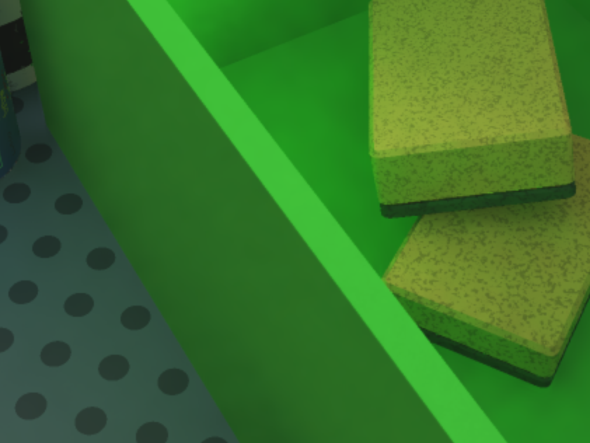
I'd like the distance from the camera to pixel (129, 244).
516 mm
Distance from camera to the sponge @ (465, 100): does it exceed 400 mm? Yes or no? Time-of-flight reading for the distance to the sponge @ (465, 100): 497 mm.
yes
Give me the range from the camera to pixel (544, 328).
474 mm
